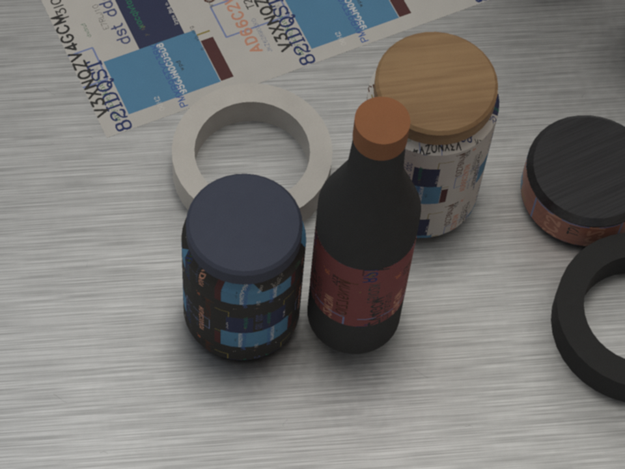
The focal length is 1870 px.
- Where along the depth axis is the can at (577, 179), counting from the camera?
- Approx. 121.7 cm.
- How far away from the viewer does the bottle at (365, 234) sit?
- Approx. 105.9 cm.
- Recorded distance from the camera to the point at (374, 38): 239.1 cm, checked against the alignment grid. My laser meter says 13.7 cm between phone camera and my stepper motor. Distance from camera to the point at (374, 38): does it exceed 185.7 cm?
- Yes.
